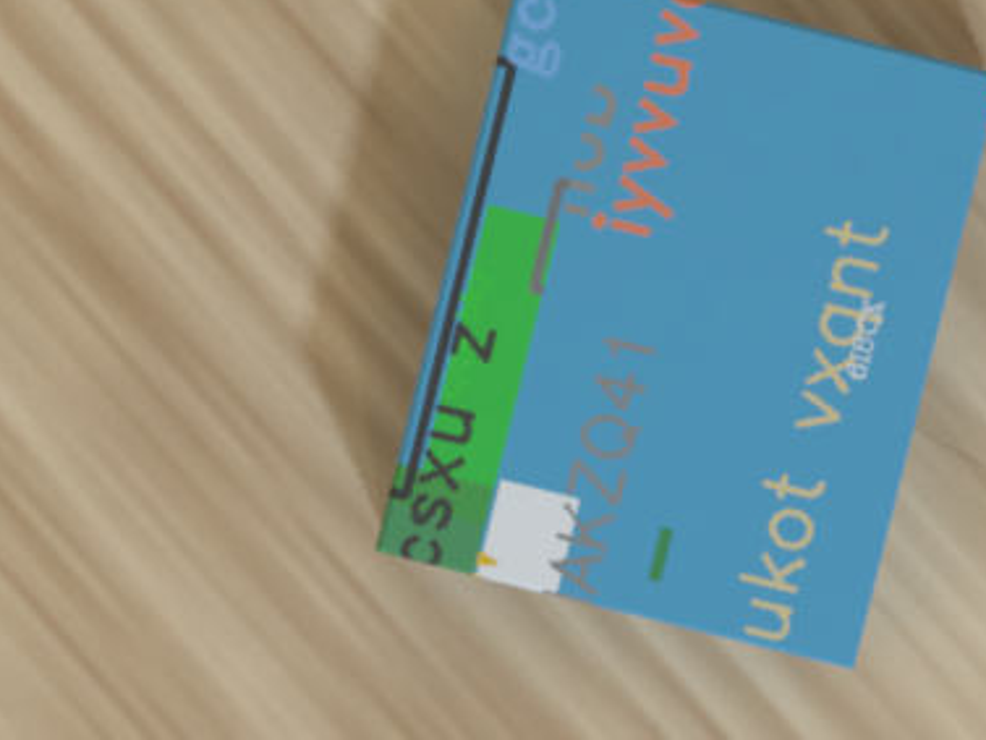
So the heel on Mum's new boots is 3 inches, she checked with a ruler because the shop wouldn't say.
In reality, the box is 3 inches wide.
